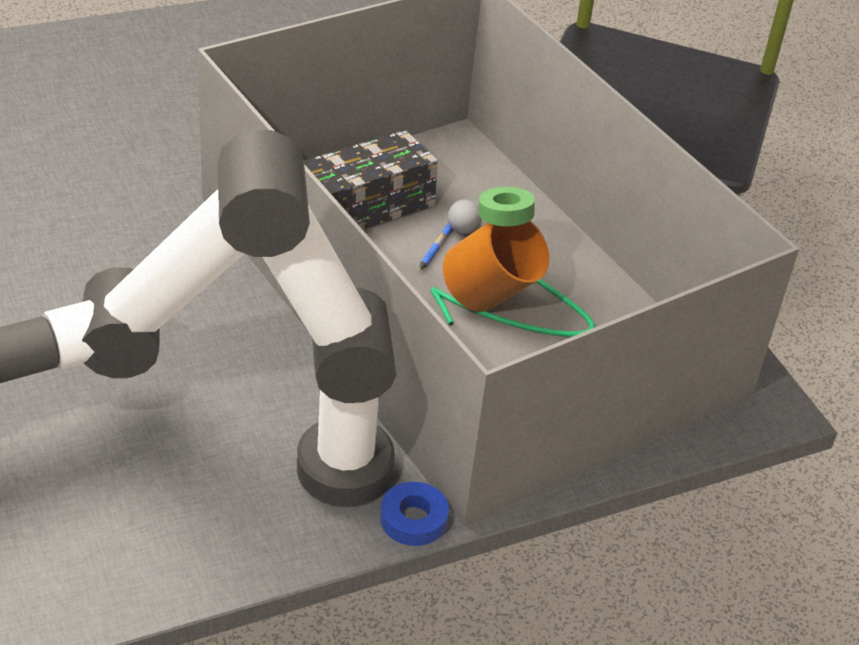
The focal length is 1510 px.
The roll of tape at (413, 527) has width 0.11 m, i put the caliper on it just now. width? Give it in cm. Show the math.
Physical size = 11.0 cm, as given
No estimate is needed, so the answer is 11.0 cm.
